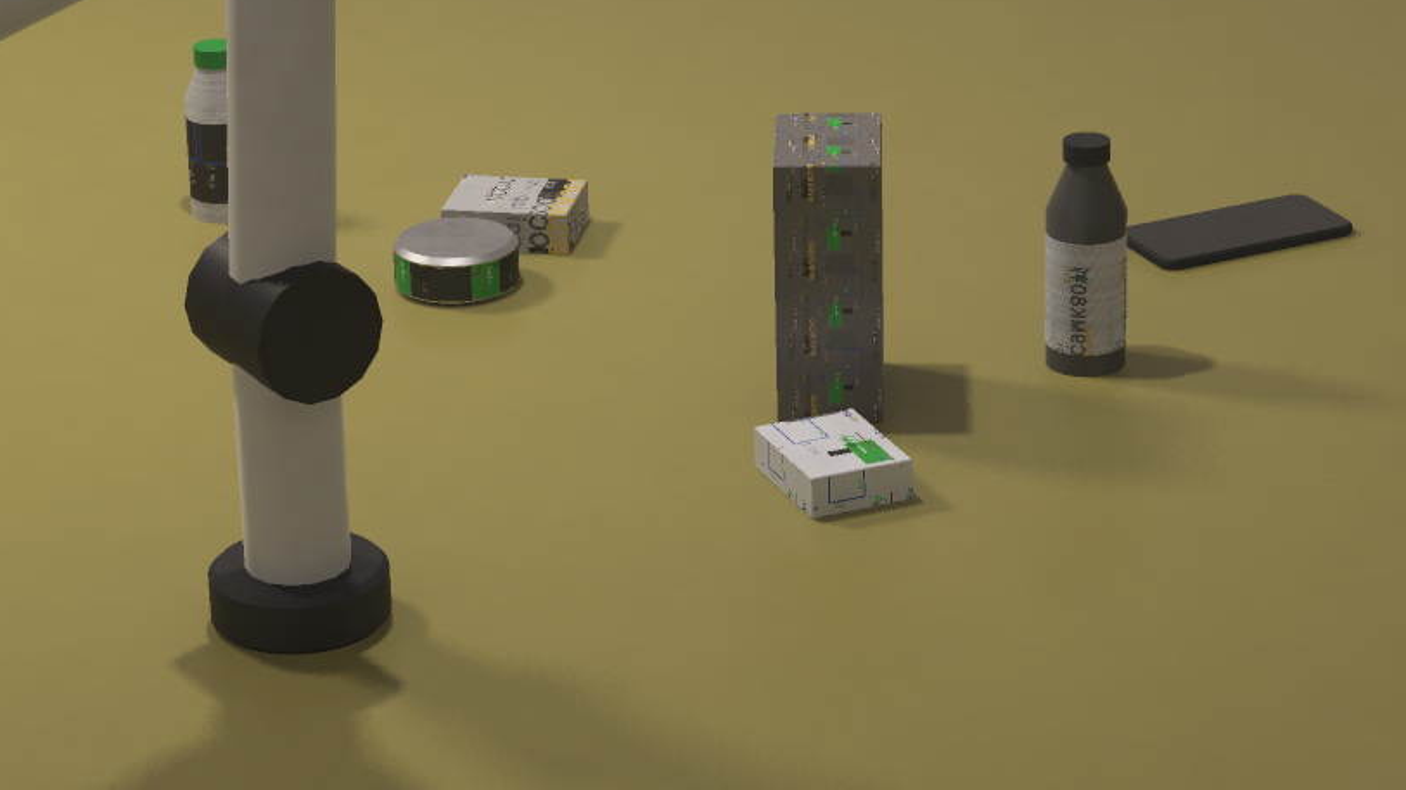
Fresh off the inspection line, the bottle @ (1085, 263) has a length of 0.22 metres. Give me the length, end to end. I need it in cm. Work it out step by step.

Real size ~ 22.0 cm, as given
No estimate is needed, so the answer is 22.0 cm.
